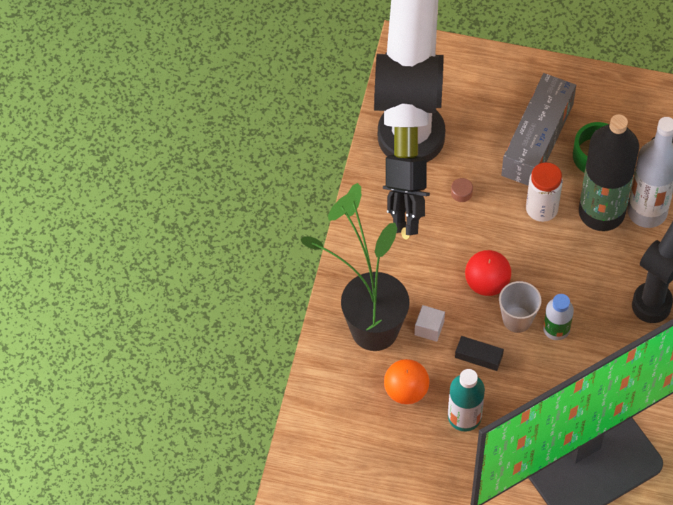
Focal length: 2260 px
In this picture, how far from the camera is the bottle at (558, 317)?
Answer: approximately 13.2 ft
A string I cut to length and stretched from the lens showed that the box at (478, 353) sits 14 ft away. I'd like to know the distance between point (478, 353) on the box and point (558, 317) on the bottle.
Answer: approximately 0.5 ft
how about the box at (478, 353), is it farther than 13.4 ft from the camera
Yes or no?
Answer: yes
